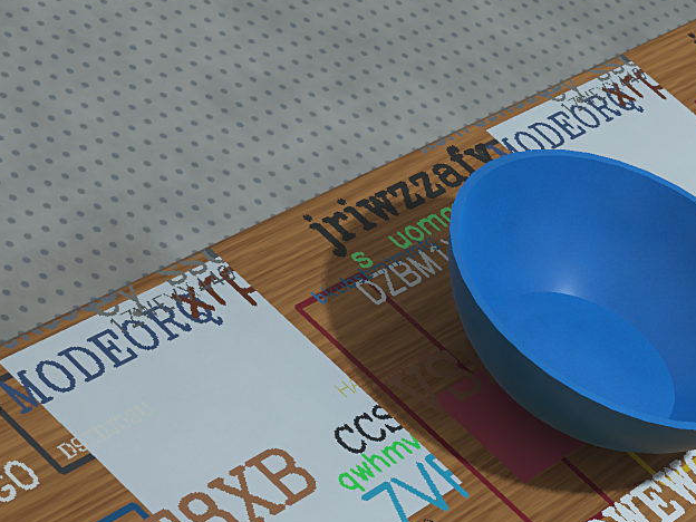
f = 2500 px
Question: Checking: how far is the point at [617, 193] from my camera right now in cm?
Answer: 81

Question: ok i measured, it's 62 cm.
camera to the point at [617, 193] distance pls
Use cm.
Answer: 62

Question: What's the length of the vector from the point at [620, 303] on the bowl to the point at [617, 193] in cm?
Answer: 3

